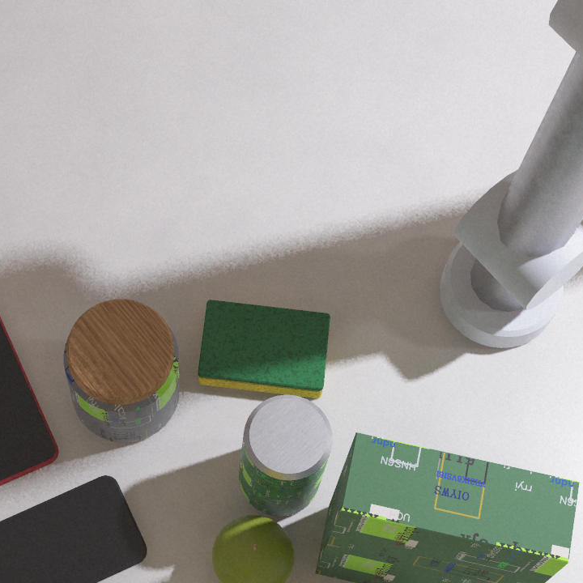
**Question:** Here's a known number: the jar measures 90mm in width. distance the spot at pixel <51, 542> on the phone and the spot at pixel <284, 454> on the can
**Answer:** 224mm

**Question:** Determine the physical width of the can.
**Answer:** 64mm

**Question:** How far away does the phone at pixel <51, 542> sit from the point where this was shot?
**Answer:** 1216mm

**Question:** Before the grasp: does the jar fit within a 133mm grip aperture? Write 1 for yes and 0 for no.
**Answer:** 1

